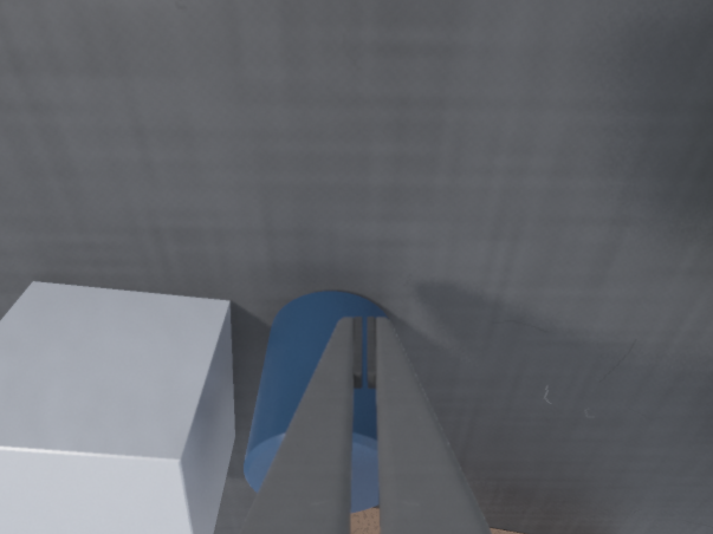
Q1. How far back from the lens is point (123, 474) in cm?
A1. around 10.9 cm

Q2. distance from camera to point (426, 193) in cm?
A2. around 12.4 cm

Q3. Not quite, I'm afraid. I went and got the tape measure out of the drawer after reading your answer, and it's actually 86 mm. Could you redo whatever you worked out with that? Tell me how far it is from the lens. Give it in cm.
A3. 8.6 cm

